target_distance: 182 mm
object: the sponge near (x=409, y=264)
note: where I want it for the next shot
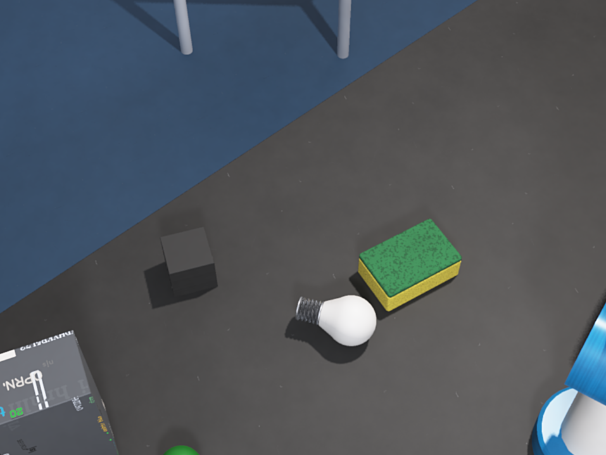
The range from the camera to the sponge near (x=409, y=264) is 1038 mm.
